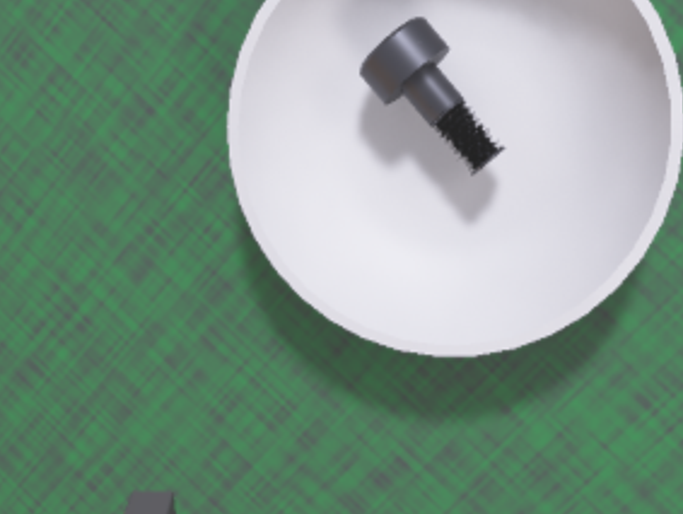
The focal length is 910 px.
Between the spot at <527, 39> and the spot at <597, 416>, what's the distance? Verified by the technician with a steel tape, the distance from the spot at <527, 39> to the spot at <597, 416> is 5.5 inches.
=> 5.5 inches.
